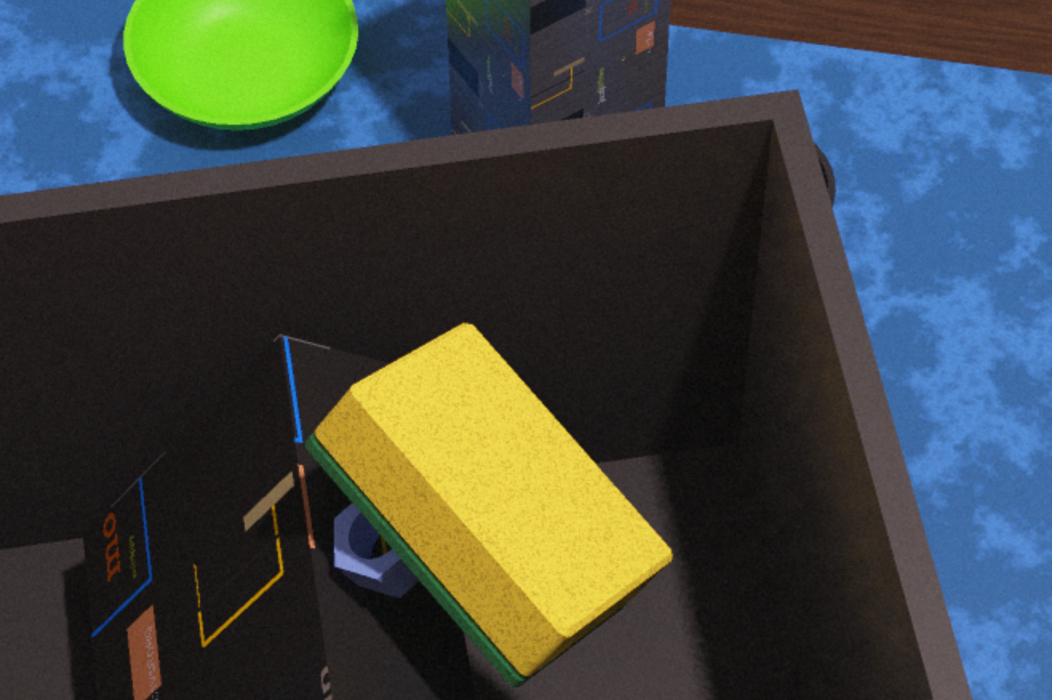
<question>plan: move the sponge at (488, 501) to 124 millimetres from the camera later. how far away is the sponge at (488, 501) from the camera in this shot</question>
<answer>952 millimetres</answer>
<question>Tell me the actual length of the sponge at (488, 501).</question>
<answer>112 millimetres</answer>
